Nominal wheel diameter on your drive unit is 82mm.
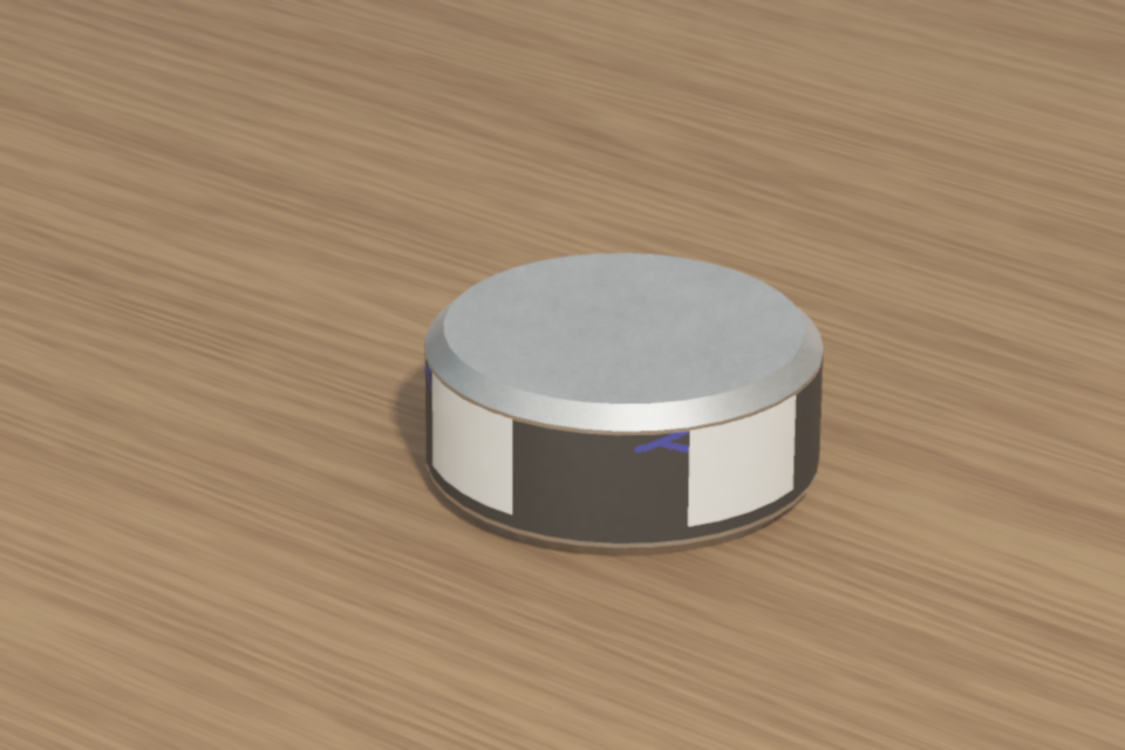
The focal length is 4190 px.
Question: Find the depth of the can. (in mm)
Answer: 859

